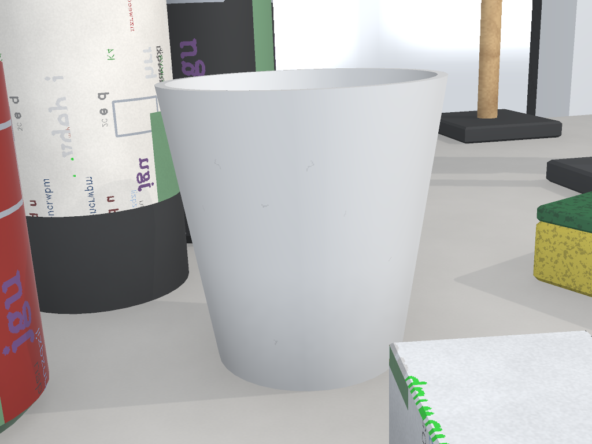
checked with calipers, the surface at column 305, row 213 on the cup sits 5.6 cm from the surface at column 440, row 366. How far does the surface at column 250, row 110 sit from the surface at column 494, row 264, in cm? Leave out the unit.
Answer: 17.5
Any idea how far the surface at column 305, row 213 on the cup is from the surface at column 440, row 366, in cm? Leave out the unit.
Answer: 5.6
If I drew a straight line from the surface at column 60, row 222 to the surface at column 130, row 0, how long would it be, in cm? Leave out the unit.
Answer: 8.7
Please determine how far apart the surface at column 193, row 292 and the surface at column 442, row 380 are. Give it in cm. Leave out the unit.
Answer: 16.3
